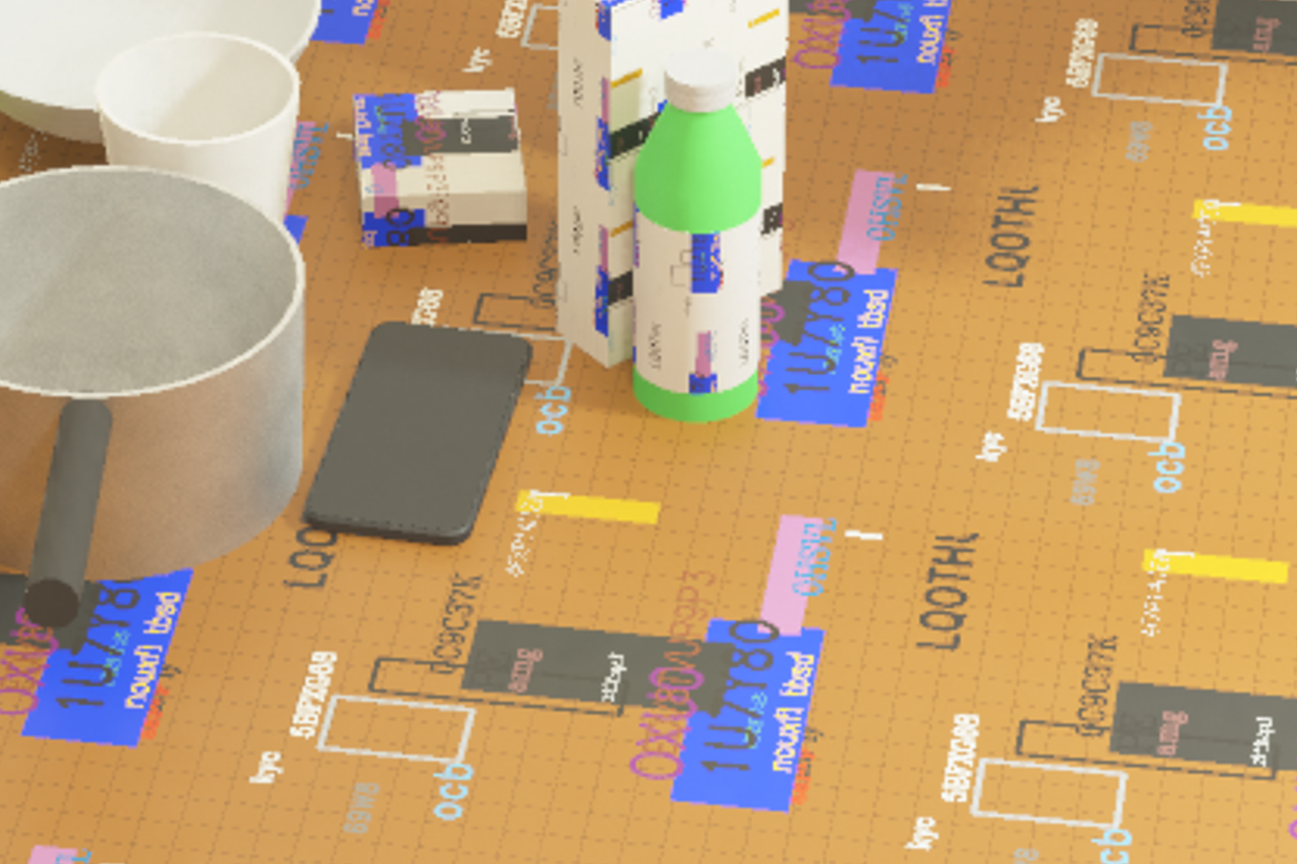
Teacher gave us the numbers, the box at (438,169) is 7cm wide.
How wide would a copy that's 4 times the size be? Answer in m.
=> 0.28 meters
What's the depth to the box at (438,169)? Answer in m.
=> 3.1 meters
